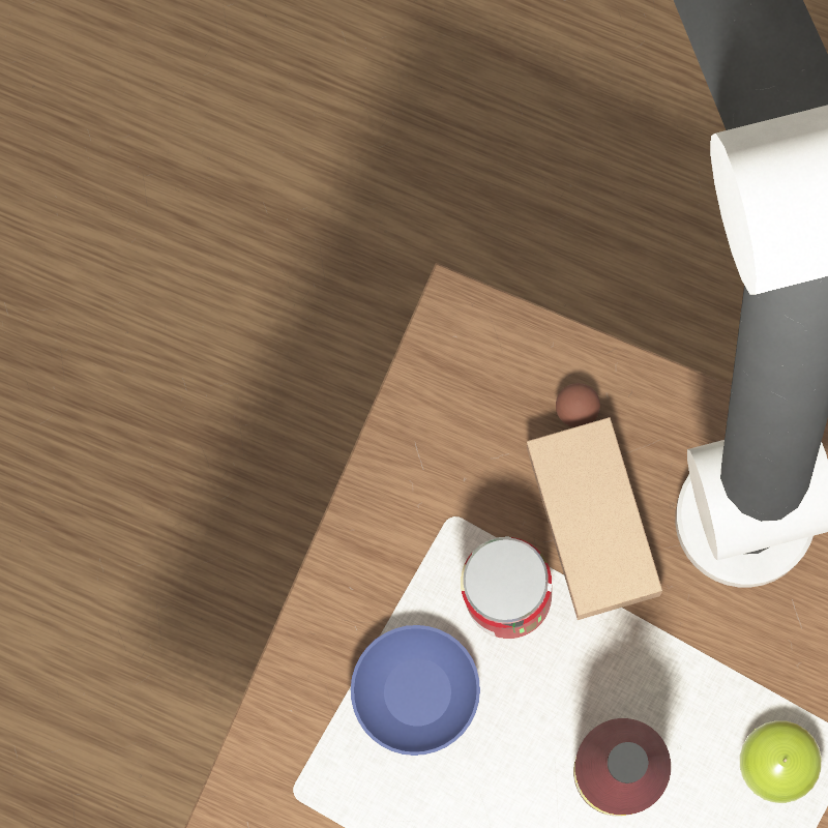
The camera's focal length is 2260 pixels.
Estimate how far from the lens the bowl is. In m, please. 1.98
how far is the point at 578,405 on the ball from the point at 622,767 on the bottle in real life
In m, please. 0.42
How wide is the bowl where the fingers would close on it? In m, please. 0.11
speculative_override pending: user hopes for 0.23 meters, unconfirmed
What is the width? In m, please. 0.11
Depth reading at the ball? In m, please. 1.99
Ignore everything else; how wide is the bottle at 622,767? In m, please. 0.08
